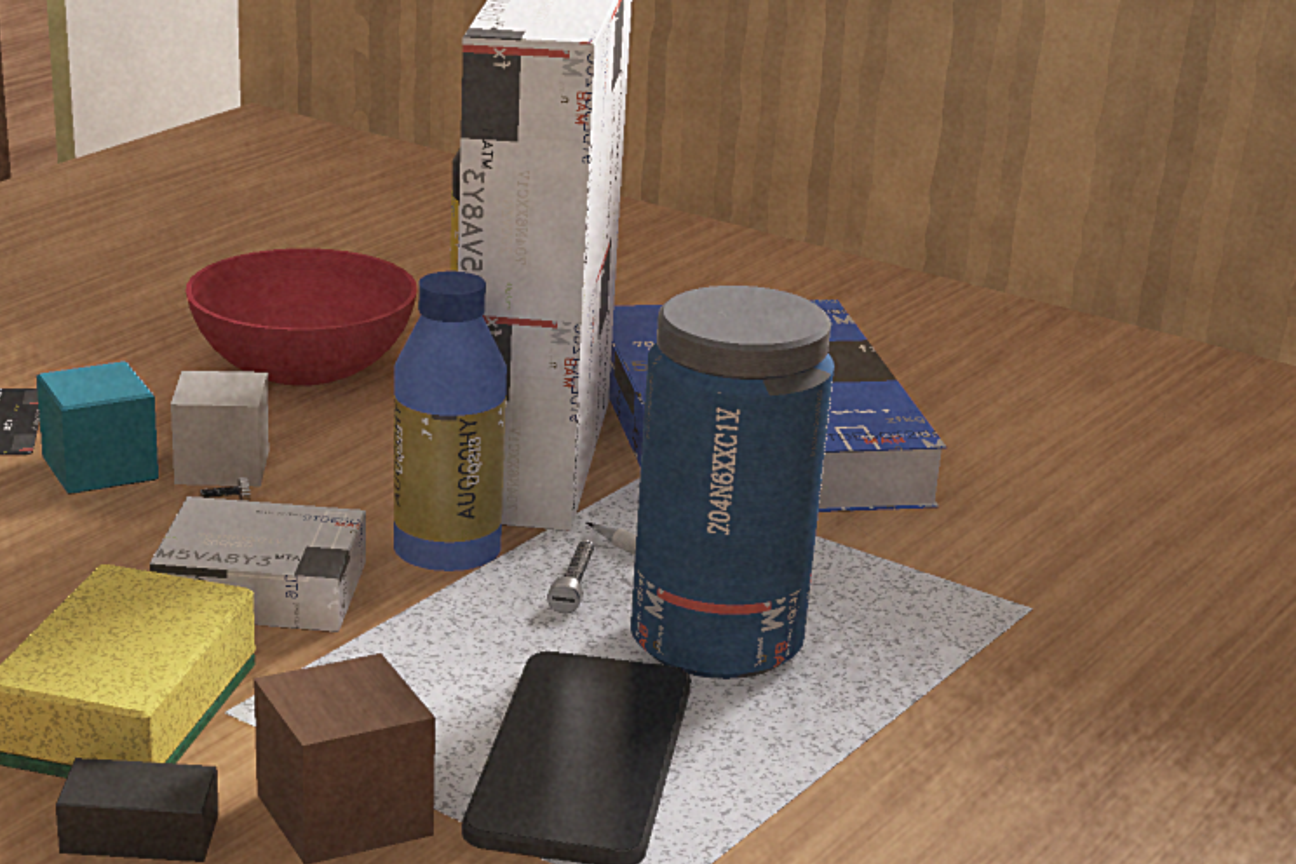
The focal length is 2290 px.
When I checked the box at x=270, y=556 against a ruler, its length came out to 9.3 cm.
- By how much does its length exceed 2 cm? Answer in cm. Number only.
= 7.3
